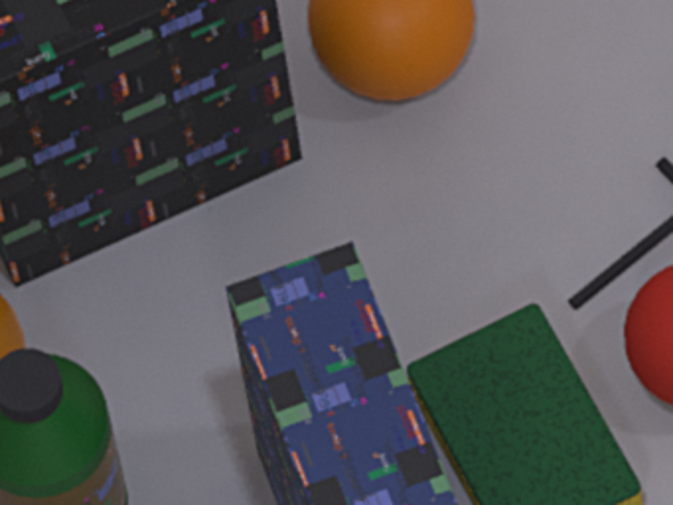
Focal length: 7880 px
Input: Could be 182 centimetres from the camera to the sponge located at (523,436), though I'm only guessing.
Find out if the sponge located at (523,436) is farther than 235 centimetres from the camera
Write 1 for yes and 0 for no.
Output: 1
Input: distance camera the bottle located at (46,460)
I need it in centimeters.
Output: It's about 343 centimetres away.
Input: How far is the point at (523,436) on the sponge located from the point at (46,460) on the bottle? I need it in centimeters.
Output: Somewhere around 22 centimetres.
